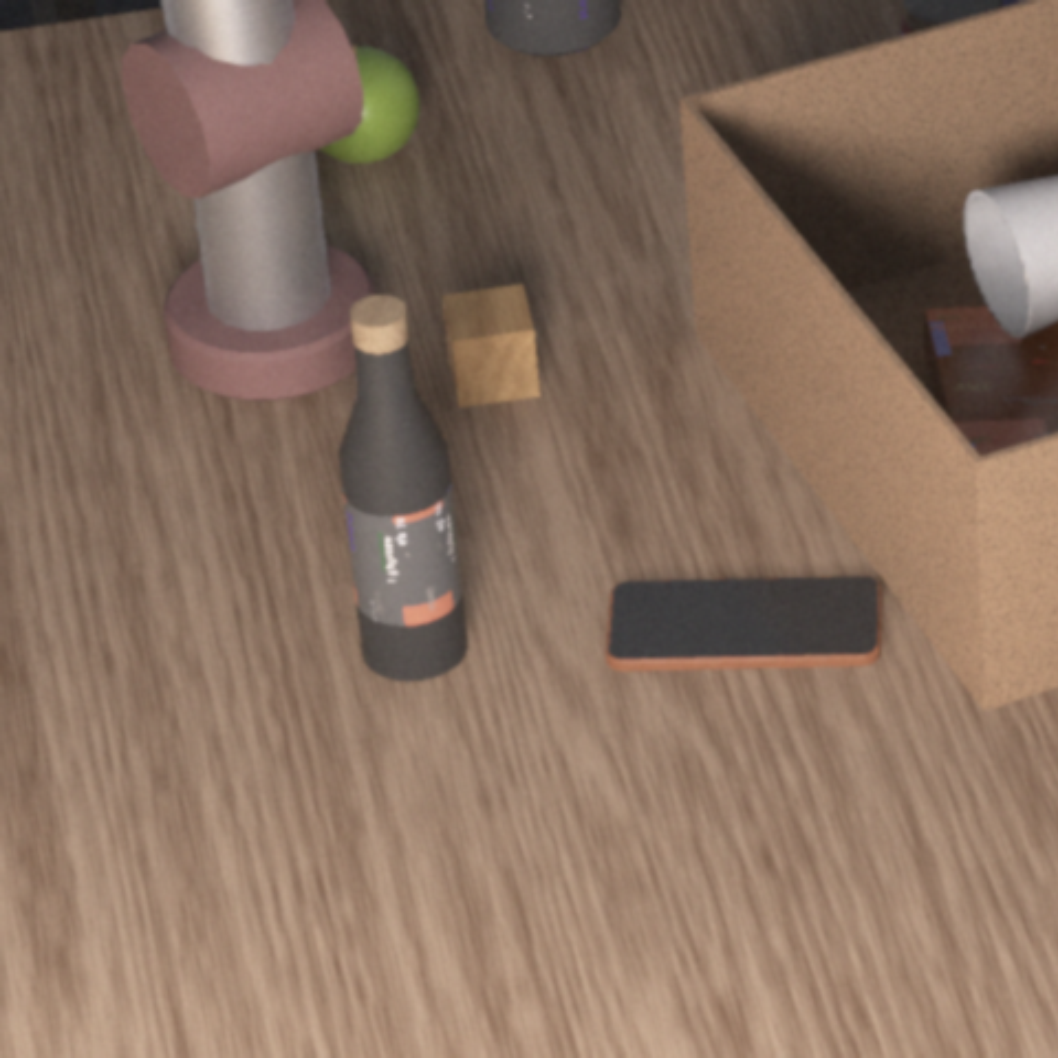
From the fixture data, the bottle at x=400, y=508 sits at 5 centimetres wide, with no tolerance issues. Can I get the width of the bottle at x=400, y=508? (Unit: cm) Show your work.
Real size: about 5.0 cm (as stated)
No estimate is needed, so the answer is 5.0 cm.
